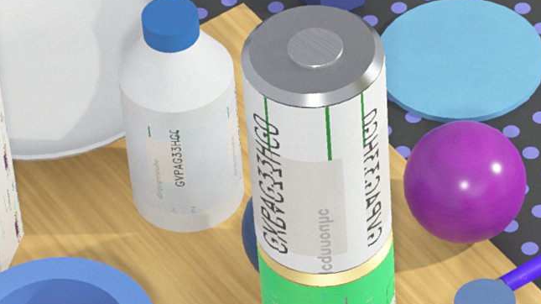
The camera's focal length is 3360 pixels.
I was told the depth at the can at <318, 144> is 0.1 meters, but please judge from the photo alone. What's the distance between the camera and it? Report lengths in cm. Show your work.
Actual size ≈ 6.5 cm
Edges: (247, 143), (387, 136)
Size in the image = √((387 − 247)² + (143 − 136)²) = 140 px
Depth = focal length × actual size ÷ size in the image = 3360 × 6.5 ÷ 140 = 156.0 cm
